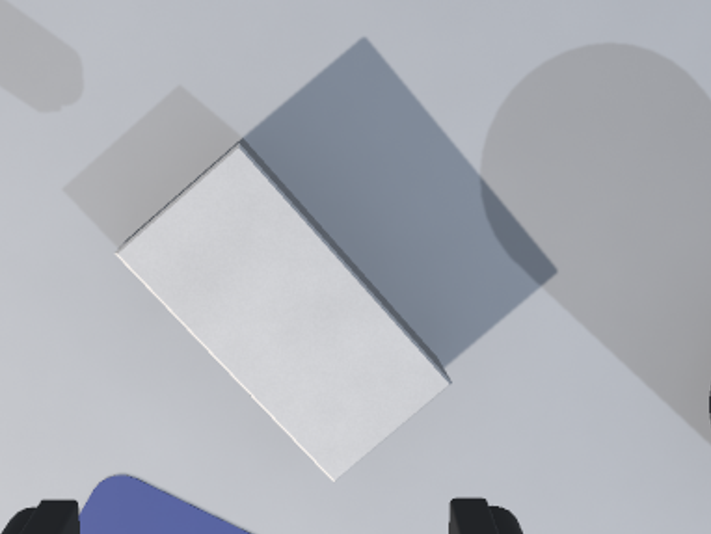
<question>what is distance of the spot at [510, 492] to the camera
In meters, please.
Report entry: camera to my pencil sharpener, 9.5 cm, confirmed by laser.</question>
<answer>Roughly 0.277 metres.</answer>
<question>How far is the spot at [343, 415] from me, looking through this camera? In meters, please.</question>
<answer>About 0.24 metres from the camera.</answer>
